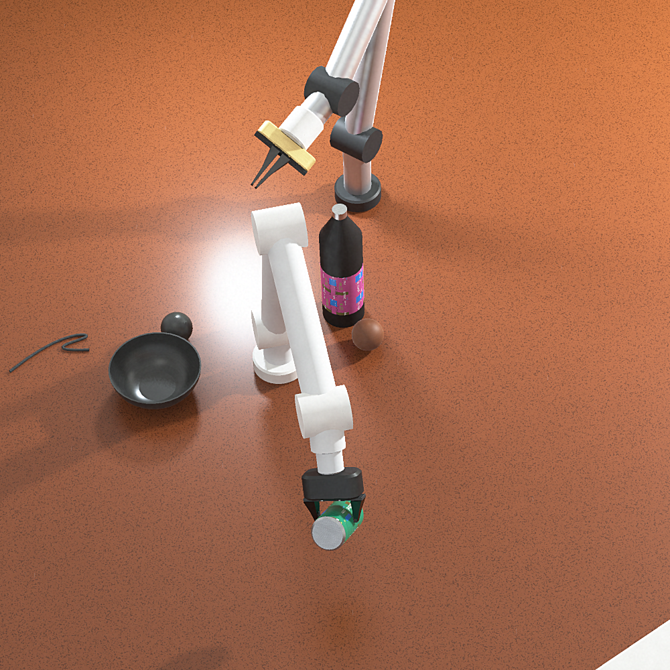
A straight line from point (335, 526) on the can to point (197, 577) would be 0.36 m long.
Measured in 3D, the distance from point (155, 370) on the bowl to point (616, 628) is 1.1 m.
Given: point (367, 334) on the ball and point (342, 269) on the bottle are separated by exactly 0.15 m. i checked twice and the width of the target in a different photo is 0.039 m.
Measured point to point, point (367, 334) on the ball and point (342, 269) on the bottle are 0.15 m apart.
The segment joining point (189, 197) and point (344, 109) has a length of 0.55 m.
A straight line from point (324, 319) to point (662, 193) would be 0.82 m long.
